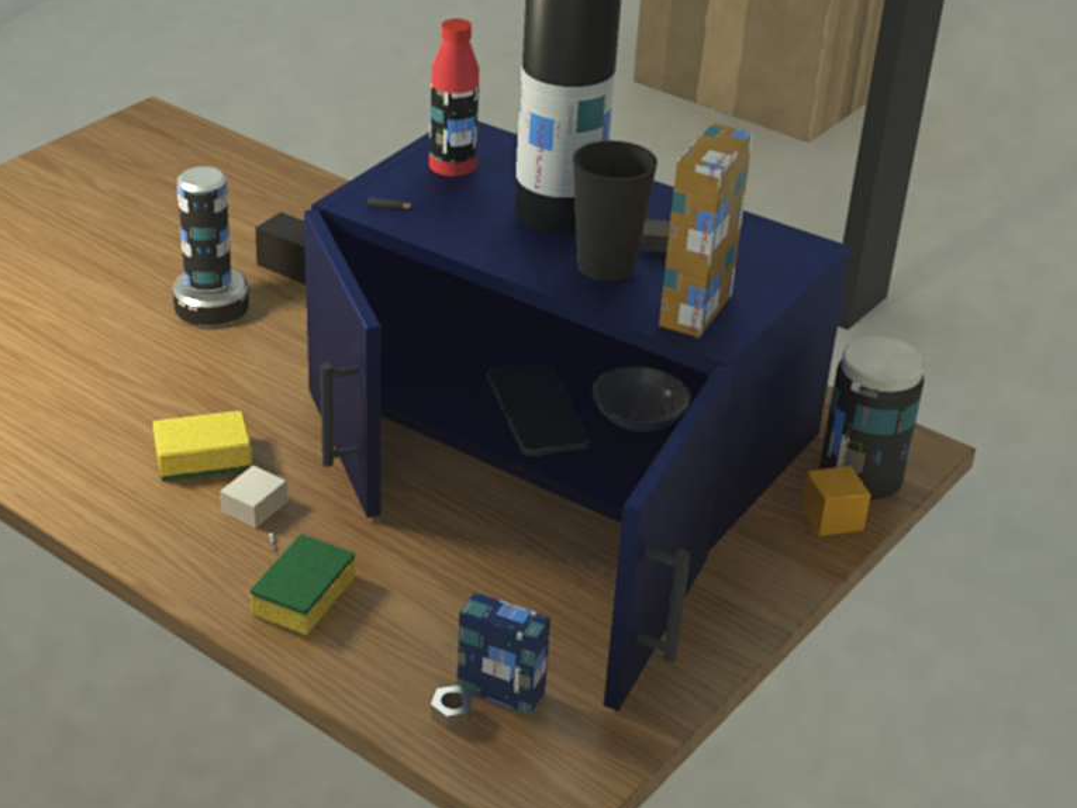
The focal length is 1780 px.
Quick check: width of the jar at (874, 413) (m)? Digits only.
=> 0.08
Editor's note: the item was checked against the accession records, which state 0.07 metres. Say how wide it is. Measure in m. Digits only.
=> 0.07
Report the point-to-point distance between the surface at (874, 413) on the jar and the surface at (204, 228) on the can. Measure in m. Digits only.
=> 0.65
